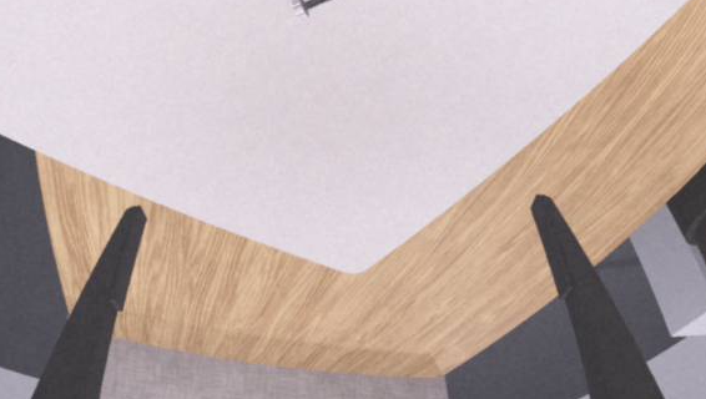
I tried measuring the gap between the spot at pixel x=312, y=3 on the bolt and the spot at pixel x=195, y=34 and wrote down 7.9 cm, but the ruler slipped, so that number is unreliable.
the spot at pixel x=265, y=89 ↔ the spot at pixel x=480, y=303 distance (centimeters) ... 35.6
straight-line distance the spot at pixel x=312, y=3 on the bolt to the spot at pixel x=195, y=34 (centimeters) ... 6.9
